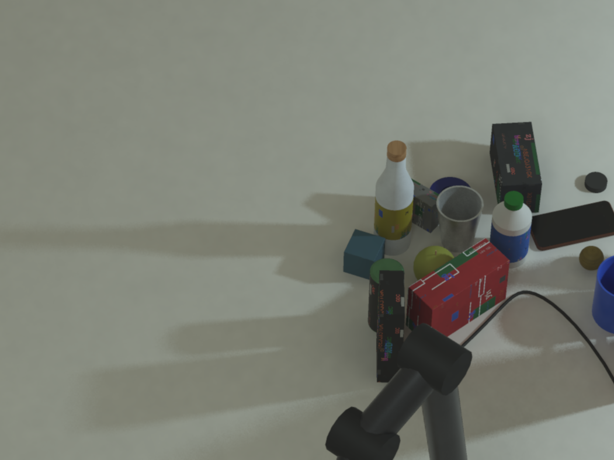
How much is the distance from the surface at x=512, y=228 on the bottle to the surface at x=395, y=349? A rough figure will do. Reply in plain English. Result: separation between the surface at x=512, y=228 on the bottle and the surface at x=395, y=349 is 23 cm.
23 cm, going by the figure you gave.
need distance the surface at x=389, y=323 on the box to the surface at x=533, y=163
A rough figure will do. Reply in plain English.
I get 36 cm.
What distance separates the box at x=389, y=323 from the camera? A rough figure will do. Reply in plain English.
316 cm from the camera.
